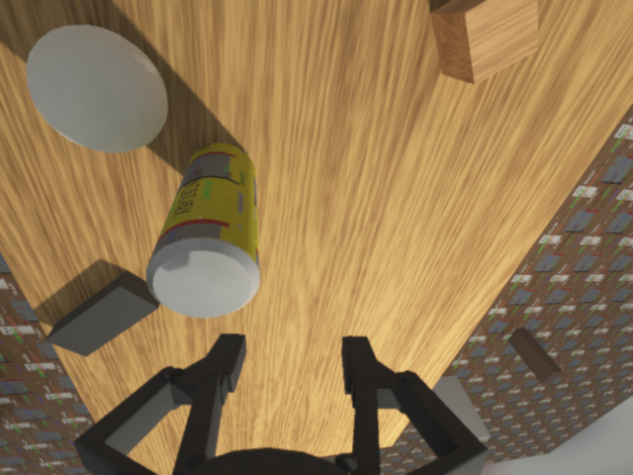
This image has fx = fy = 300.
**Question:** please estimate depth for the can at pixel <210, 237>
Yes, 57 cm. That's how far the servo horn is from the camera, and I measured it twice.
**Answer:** 13.6 cm or so.

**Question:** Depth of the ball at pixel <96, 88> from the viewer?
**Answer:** It's about 15 cm away.

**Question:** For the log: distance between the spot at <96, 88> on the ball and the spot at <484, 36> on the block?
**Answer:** Looks like 22.1 cm.

